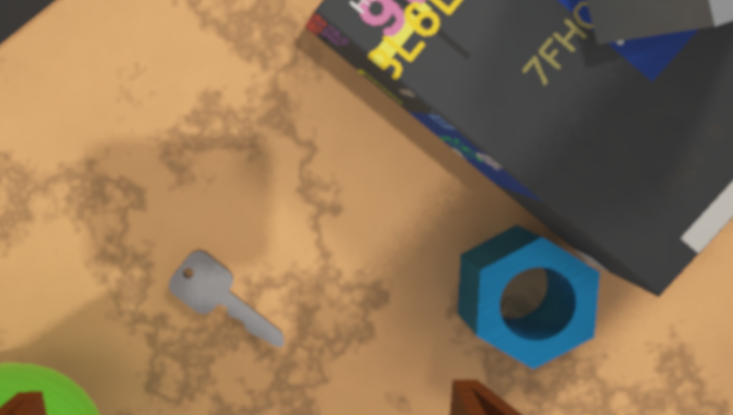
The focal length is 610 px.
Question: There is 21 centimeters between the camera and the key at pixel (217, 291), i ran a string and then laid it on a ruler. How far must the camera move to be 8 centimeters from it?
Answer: That would be 13 centimeters.

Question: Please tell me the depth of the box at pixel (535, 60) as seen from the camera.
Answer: That's 17.7 centimeters.

